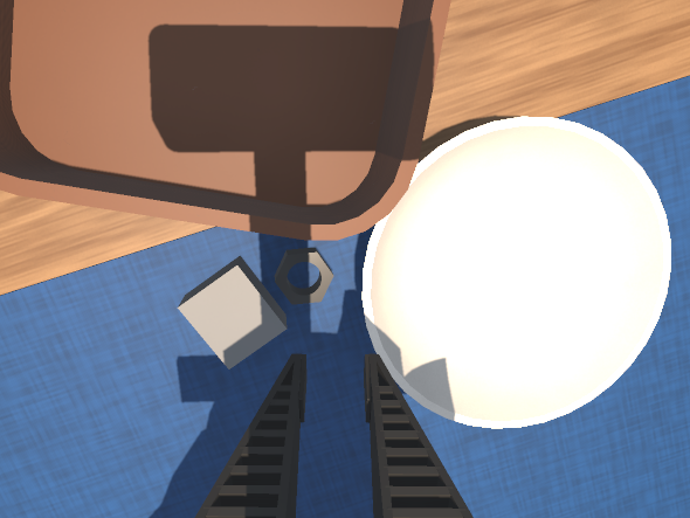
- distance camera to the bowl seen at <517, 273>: 22.1 cm
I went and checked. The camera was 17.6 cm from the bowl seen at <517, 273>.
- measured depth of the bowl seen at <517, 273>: 17.6 cm
